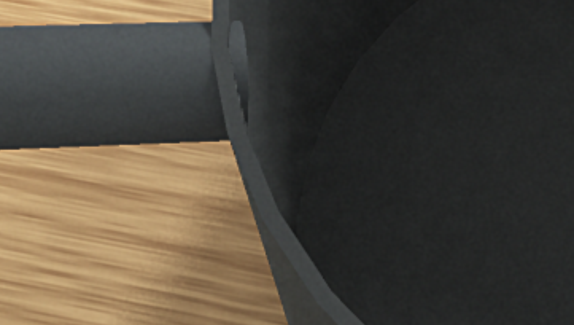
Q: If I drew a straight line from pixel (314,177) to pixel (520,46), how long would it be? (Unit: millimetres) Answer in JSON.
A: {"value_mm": 65}
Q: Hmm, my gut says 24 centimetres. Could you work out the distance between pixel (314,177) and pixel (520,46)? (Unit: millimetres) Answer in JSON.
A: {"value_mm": 65}
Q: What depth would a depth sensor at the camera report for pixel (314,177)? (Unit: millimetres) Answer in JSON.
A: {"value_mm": 380}
